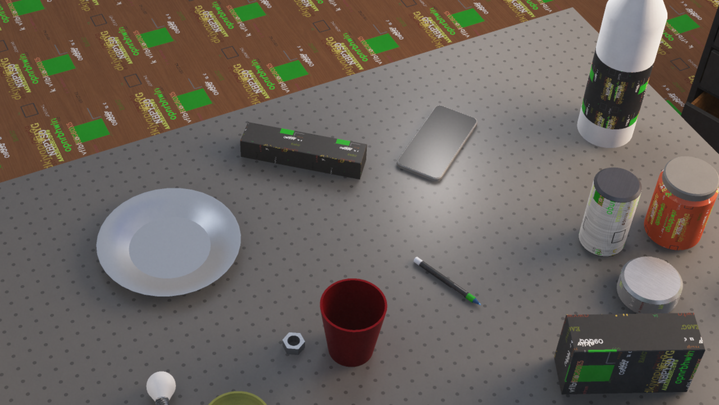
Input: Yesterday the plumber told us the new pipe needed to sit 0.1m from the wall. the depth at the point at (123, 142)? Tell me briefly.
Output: The depth of the point at (123, 142) is 3m.
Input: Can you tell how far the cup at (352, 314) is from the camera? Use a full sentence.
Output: Relative to the camera, the cup at (352, 314) sits at a depth of 1.5m.
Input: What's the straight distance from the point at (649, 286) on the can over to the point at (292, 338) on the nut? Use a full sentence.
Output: The direct distance between the point at (649, 286) on the can and the point at (292, 338) on the nut works out to 0.5m.
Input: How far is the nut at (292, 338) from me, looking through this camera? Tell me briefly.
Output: The camera is separated from the nut at (292, 338) by 1.5m.
